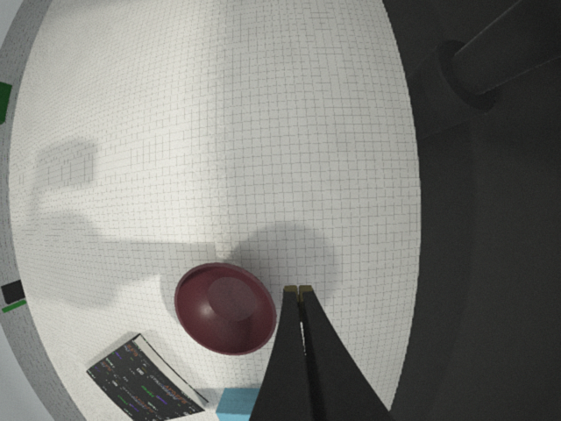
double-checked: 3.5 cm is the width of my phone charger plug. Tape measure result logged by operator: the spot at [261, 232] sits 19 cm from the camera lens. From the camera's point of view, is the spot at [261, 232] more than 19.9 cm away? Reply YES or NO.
NO.
